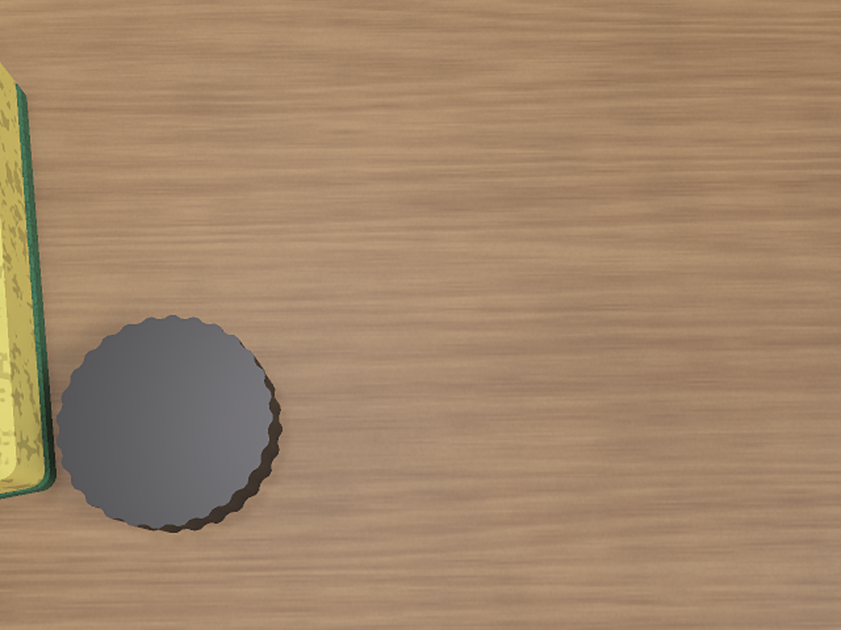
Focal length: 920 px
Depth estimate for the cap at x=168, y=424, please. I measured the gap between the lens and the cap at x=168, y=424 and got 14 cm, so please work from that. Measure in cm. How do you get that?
Distance from the camera ~ 14.0 cm (as stated)
So the depth is 14.0 cm.
